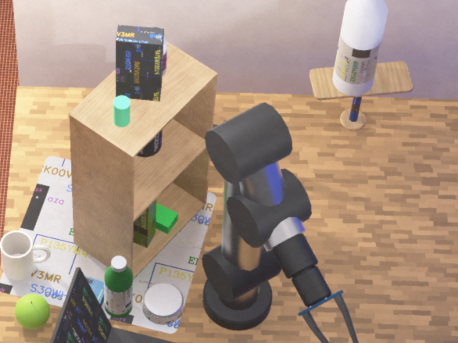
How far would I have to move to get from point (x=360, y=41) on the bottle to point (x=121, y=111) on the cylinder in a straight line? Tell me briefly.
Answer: Close to 0.61 m.
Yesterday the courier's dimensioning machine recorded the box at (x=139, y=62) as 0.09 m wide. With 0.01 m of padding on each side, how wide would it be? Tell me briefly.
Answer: That would be 0.11 m.
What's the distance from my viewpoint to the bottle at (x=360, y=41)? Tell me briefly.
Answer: The depth is 3.51 m.
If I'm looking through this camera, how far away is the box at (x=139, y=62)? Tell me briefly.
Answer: The depth is 3.16 m.
